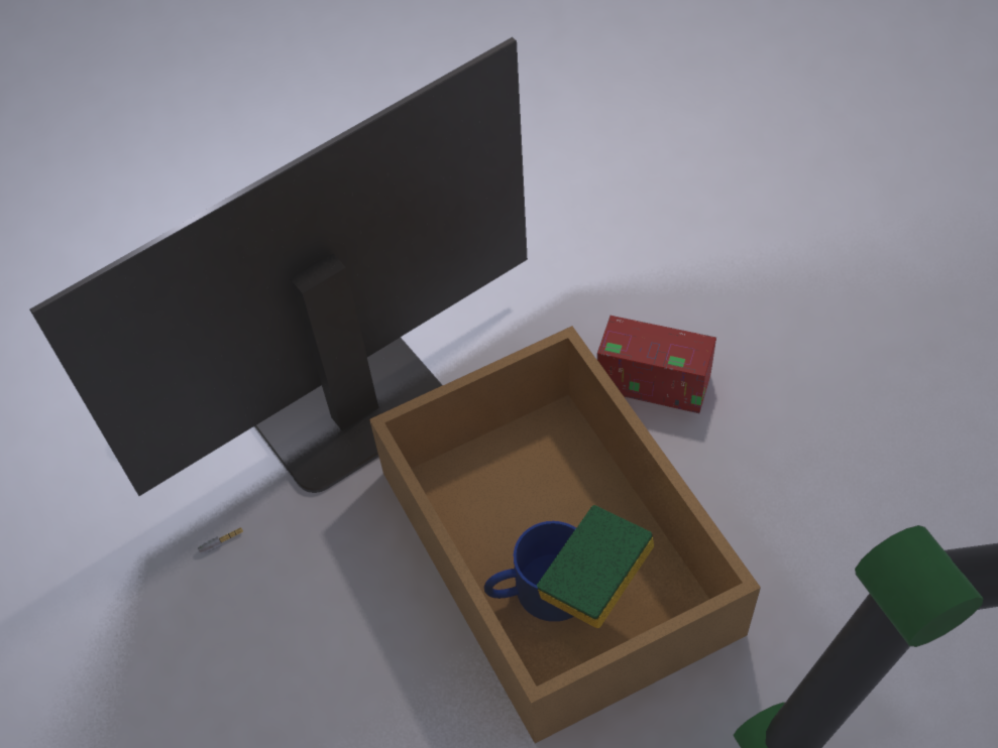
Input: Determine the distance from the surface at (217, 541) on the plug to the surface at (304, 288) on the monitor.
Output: Approximately 0.34 meters
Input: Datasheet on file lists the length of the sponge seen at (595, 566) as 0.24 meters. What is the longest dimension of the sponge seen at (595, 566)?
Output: 0.24 meters
